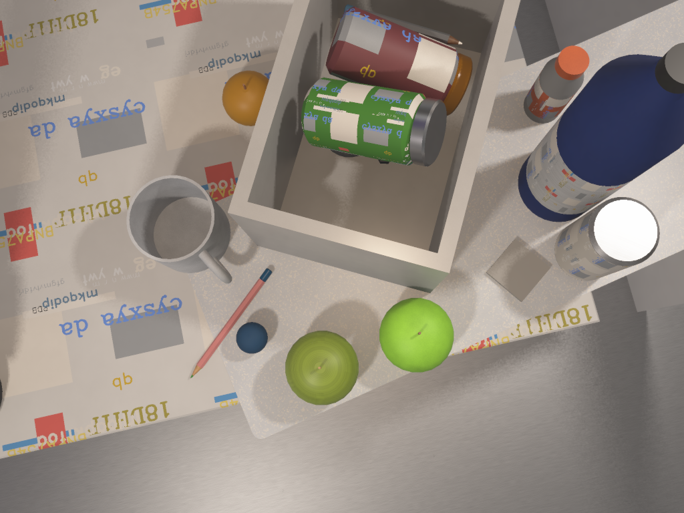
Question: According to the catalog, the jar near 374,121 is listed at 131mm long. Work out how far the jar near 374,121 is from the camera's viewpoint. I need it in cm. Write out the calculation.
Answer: Actual span = 13.1 cm (as stated)
Opposite edges: (303, 107), (444, 135)
Apparent span = √((444 - 303)² + (135 - 107)²) = 144 px
Focal length ≈ 680 px
Distance from the camera = focal length · actual span / apparent span = 680 · 13.1 / 144 = 61.9 cm
